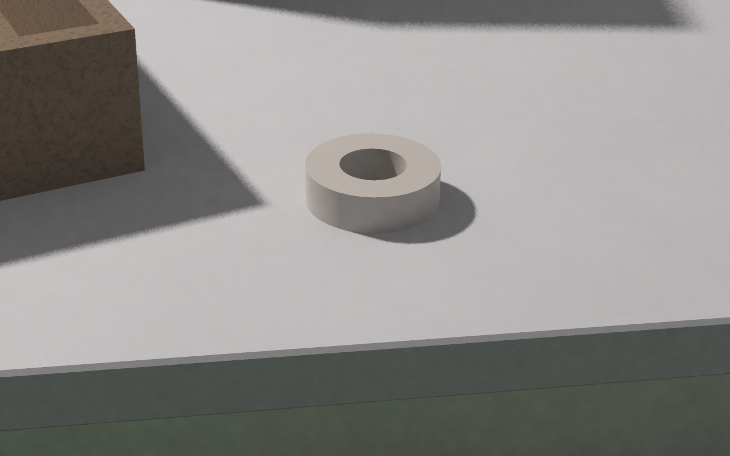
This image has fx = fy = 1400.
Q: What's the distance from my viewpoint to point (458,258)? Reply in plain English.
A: About 24.6in from the camera.
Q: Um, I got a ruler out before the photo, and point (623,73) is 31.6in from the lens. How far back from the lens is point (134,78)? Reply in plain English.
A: 26.2in from the camera.
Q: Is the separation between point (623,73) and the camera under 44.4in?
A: Yes
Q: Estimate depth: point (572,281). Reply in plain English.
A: The camera is 24in from point (572,281).
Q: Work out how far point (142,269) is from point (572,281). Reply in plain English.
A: It comes to 7.4in.
